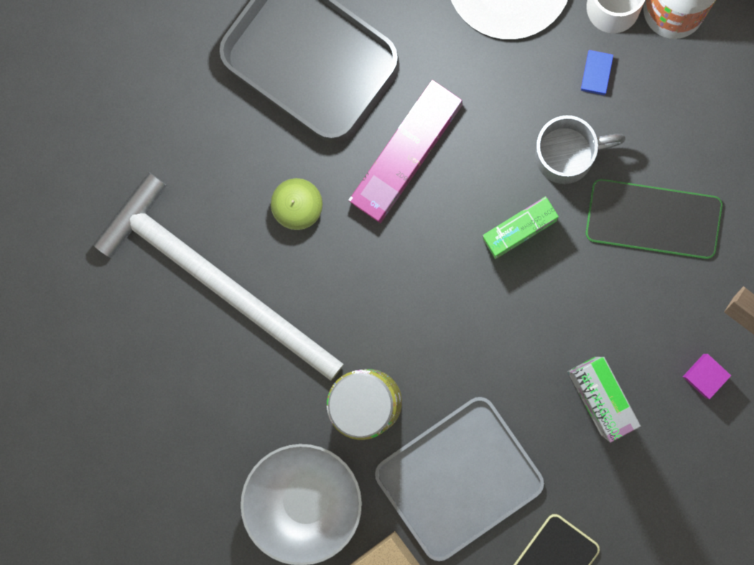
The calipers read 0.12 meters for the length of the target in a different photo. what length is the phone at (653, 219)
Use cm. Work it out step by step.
Depth ≈ 202.4 cm
Edge pixels: (589, 209), (718, 228)
Apparent size = √((718 - 589)² + (228 - 209)²) = 130 px
Focal length ≈ 1670 px
True size = depth × apparent size / focal length = 202.4 × 130 / 1670 = 15.8 cm
